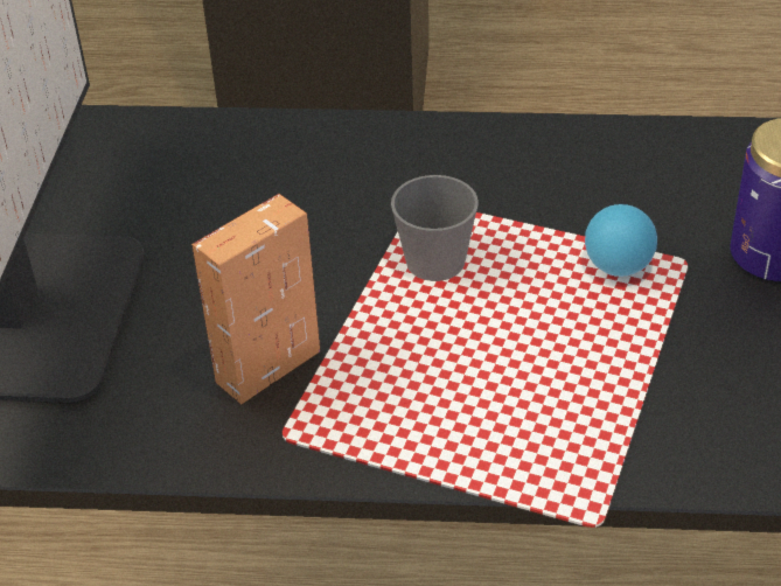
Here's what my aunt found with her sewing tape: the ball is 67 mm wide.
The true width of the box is 100 mm.
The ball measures 67 mm across.
